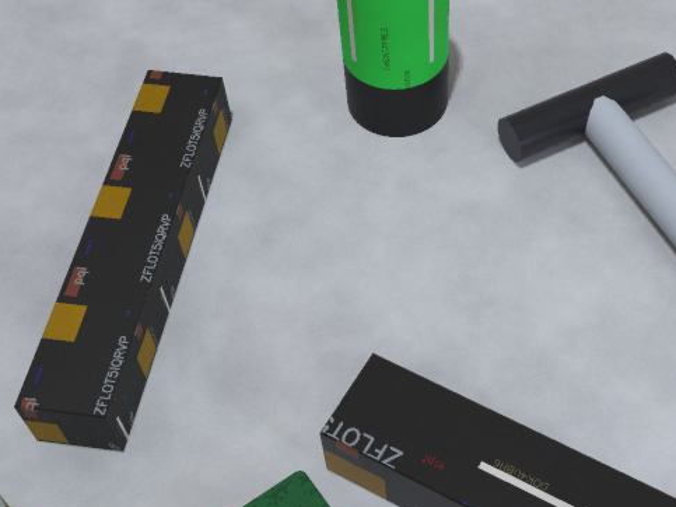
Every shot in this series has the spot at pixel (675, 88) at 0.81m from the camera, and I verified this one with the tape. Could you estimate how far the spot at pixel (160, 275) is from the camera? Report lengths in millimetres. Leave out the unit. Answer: 726
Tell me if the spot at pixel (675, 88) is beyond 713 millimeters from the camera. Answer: Yep
